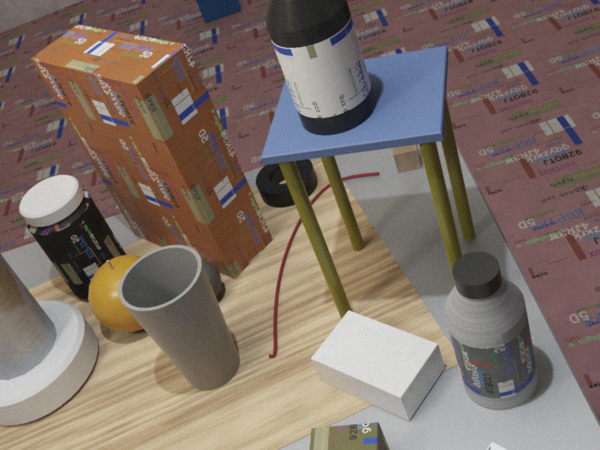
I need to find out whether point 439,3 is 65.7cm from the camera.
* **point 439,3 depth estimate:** 242.9cm
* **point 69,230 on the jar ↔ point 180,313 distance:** 19.5cm
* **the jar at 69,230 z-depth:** 73.1cm
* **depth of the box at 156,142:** 65.9cm
